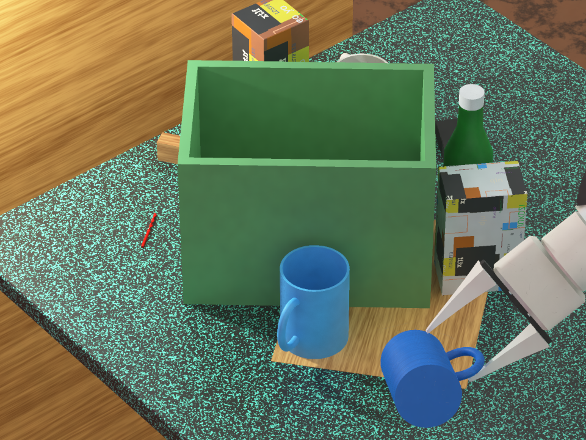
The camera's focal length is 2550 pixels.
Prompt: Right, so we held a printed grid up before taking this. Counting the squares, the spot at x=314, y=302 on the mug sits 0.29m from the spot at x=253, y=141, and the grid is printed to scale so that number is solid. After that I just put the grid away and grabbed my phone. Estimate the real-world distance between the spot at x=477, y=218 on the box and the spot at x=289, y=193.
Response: approx. 0.23m

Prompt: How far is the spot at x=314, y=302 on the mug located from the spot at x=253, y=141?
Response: 0.29m

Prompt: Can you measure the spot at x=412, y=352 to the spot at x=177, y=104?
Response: approx. 1.03m

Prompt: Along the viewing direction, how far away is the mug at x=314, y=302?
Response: approx. 2.95m

